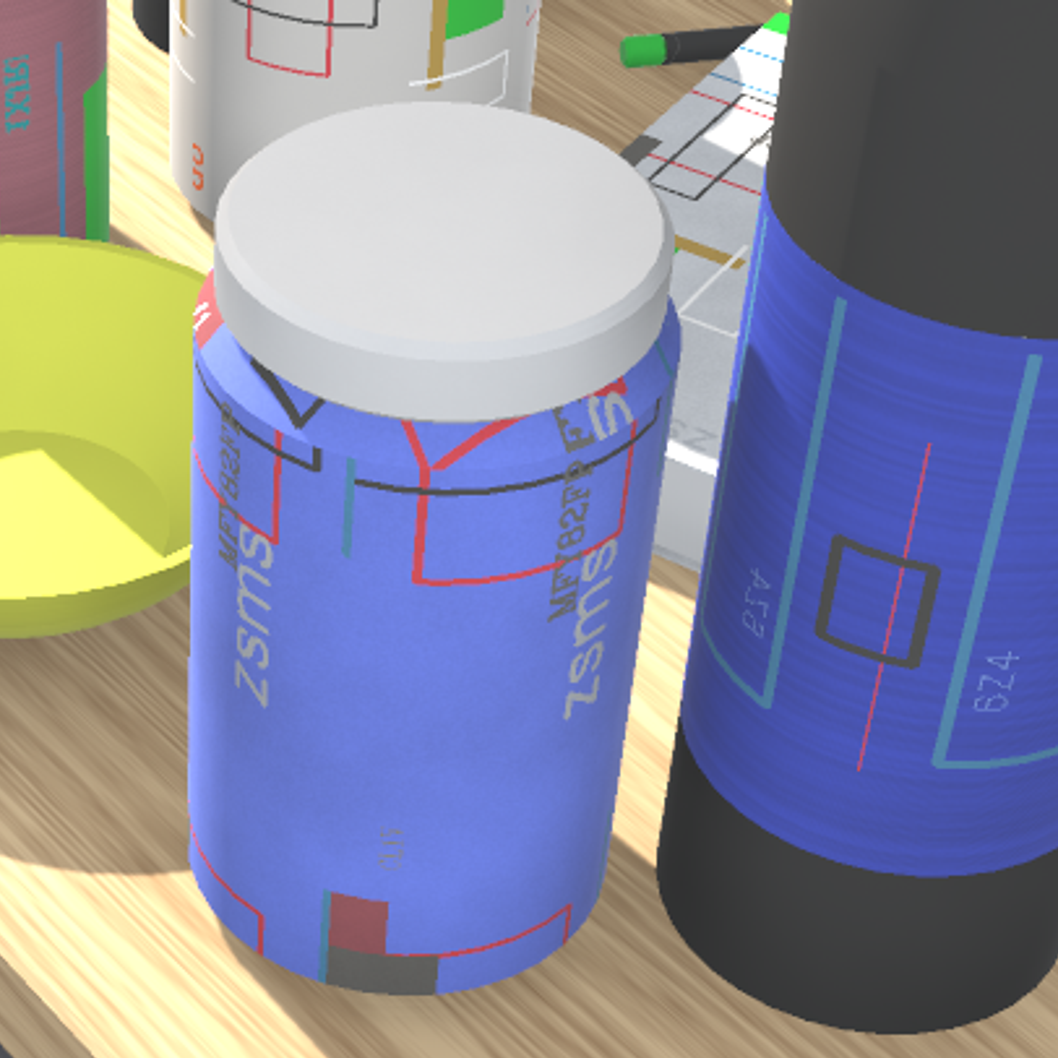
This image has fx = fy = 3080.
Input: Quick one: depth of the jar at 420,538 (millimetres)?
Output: 478
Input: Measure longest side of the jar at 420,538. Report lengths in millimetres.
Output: 155
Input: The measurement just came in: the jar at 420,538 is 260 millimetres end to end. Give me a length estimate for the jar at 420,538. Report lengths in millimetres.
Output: 260
